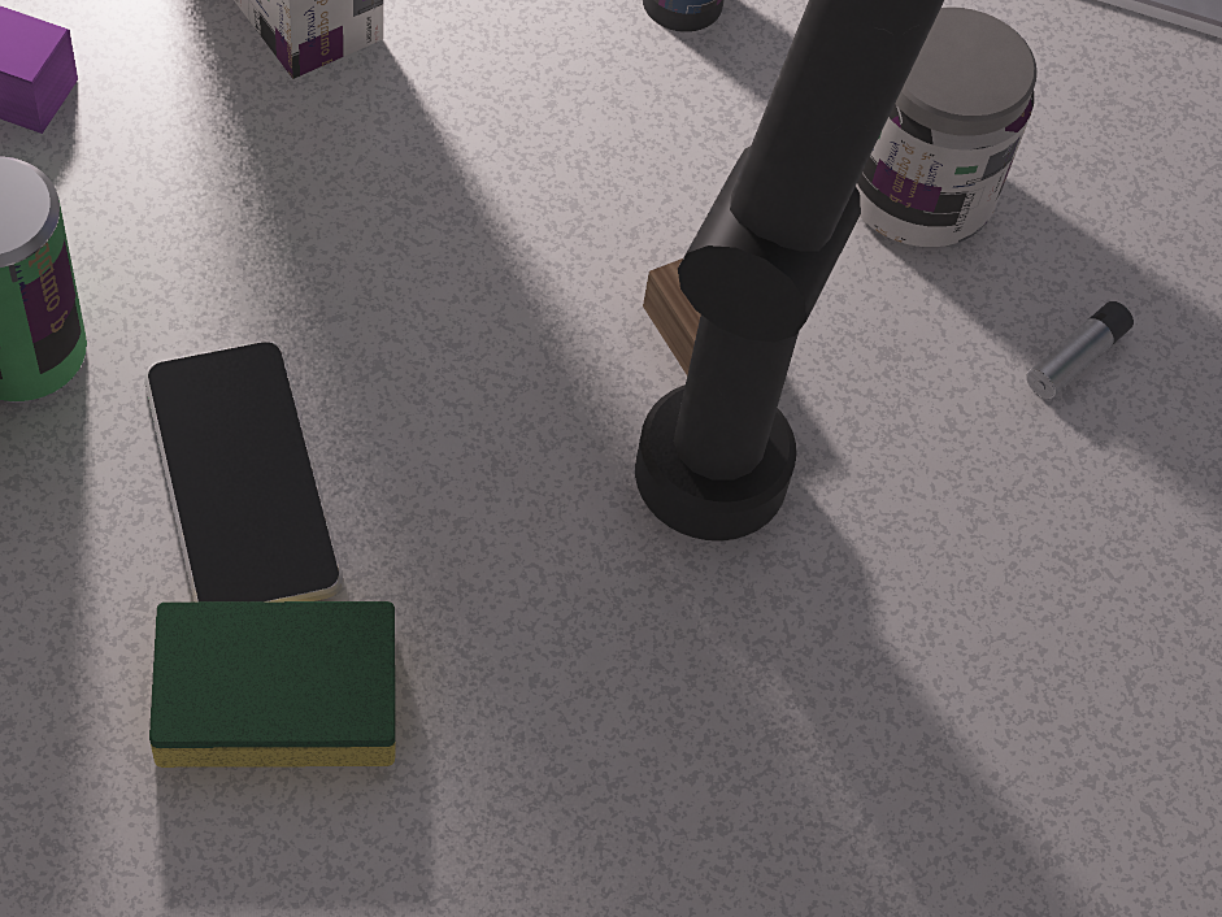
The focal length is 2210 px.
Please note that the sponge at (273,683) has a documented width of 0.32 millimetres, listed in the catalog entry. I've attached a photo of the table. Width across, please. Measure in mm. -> Roughly 76 millimetres. The 0.32 millimetres figure must have the wrong number or unit.
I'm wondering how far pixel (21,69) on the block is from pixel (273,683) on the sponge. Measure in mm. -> about 383 millimetres
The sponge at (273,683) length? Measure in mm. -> about 110 millimetres
